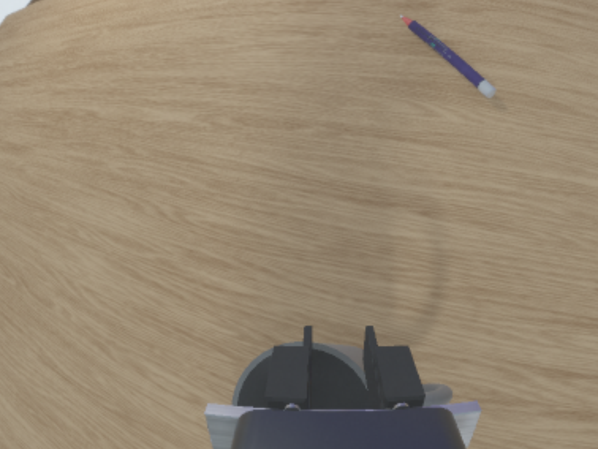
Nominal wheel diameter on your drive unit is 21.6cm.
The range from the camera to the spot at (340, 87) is 34.2cm.
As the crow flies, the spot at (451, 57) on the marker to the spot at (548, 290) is 21.7cm.
